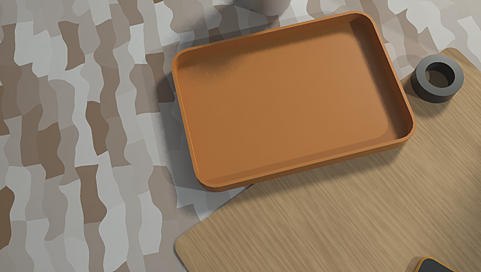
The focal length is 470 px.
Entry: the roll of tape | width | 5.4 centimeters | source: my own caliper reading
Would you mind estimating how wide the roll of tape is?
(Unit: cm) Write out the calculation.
Actual size ≈ 5.4 cm (given)
No estimate is needed, so the answer is 5.4 cm.
